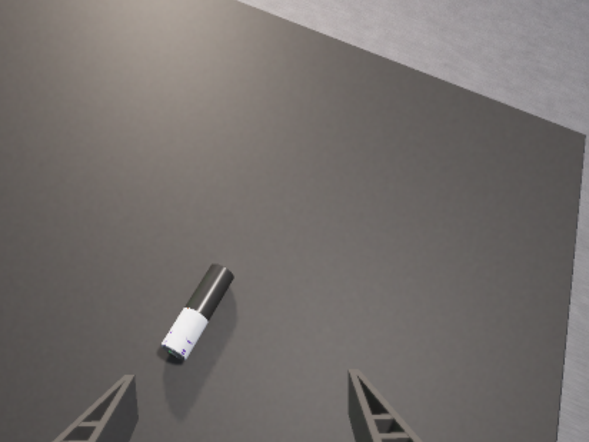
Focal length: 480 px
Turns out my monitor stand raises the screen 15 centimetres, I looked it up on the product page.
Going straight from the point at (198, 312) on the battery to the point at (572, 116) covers 180.7 centimetres.
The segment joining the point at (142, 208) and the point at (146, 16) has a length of 16.9 centimetres.
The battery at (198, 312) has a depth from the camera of 23.9 centimetres.
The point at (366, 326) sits 26.6 centimetres from the camera.
